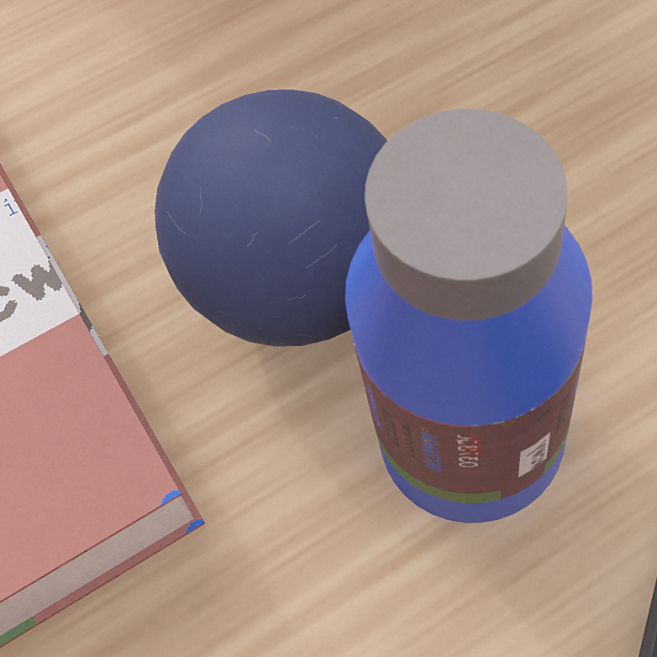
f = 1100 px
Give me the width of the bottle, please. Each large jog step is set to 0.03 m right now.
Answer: 0.041 m
